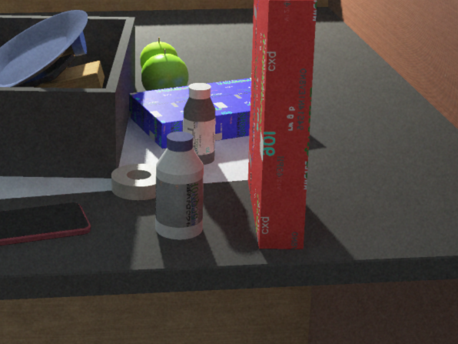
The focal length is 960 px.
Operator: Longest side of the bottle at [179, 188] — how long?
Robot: 0.123 m, roughly.
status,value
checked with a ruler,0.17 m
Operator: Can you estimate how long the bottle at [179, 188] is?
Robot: 0.17 m, going by the figure you gave.
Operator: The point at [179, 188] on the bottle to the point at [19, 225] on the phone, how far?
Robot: I get 0.267 m.
